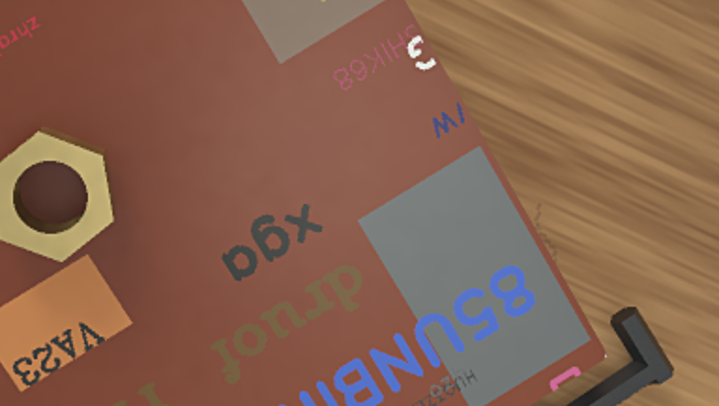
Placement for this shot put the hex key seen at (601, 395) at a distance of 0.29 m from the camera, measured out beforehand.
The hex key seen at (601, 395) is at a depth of 0.29 m.
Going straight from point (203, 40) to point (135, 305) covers 0.054 m.
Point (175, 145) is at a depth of 0.241 m.
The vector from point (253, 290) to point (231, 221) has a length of 0.015 m.
